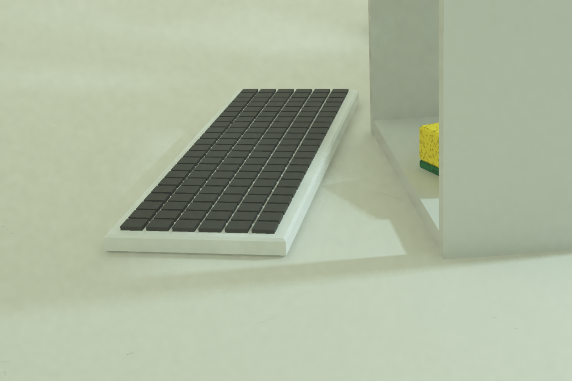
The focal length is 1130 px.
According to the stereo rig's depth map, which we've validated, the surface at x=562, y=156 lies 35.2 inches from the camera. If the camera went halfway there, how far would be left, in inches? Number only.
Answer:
17.6
